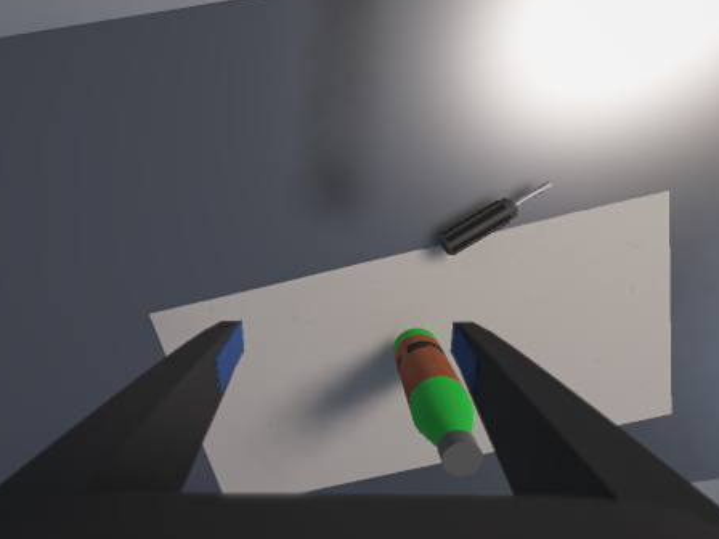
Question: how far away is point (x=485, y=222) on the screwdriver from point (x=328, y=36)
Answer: 22.9 centimetres

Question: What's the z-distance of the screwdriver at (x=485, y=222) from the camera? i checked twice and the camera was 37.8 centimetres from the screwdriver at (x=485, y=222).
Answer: 37.8 centimetres

